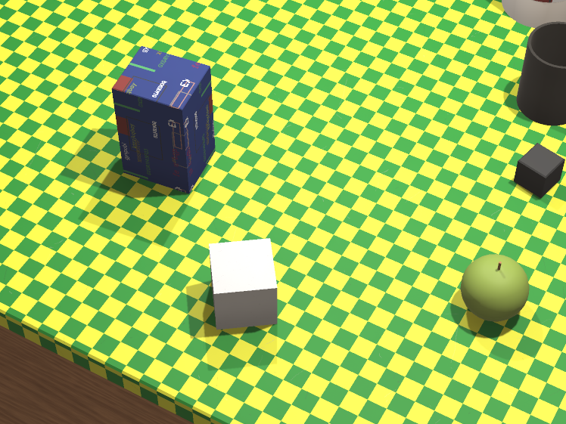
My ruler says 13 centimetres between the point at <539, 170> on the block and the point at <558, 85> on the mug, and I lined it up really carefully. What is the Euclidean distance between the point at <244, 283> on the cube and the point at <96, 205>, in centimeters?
Roughly 27.8 centimetres.
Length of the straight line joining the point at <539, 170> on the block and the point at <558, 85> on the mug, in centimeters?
13 centimetres.
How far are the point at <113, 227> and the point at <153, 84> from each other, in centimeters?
Roughly 19.9 centimetres.
